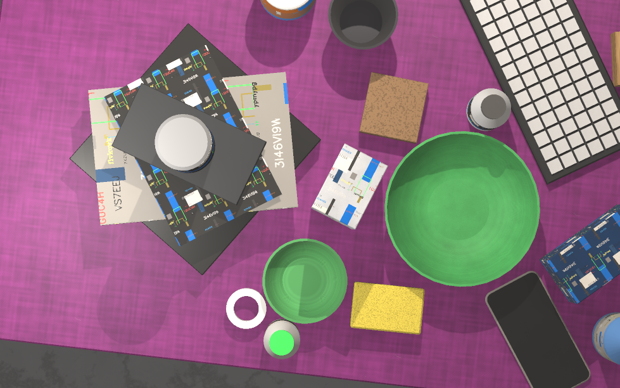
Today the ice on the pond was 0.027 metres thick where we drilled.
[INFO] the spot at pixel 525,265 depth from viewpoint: 2.6 metres
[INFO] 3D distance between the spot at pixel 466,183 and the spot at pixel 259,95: 0.3 metres
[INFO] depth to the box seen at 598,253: 2.5 metres
